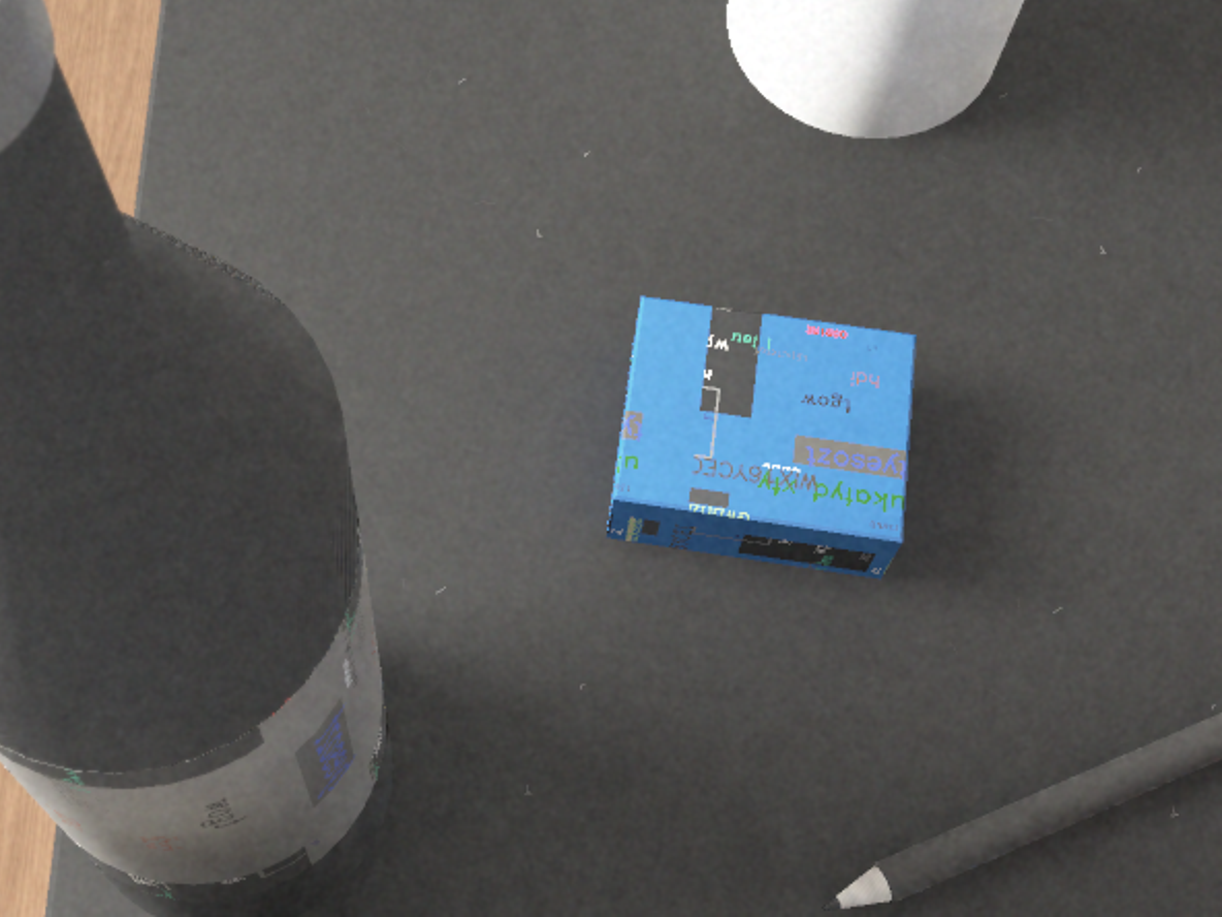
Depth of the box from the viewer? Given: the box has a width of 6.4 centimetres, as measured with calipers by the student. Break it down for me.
True span = 6.4 cm, as given
Edges: (624, 418), (906, 458)
Span in pixels = sqrt((906 - 624)^2 + (458 - 418)^2) = 285 px
Focal length ≈ 1850 px
Distance from the camera = focal length * true span / span in pixels = 1850 * 6.4 / 285 = 41.5 cm
